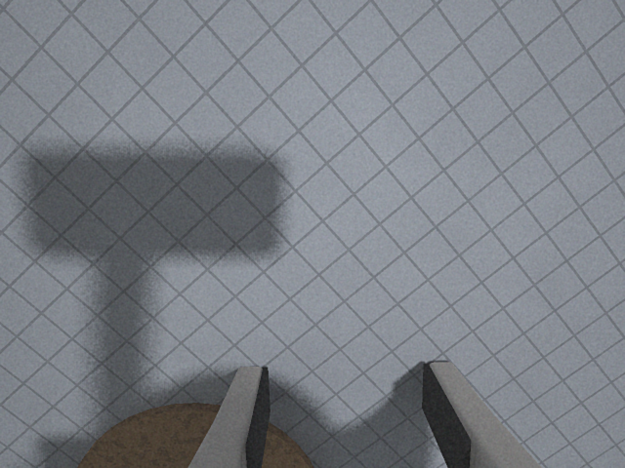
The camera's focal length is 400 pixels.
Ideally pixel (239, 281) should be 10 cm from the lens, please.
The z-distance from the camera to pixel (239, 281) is 13 cm.
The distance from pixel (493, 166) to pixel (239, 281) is 9 cm.
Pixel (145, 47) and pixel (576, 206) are 14 cm apart.
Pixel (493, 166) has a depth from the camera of 12 cm.
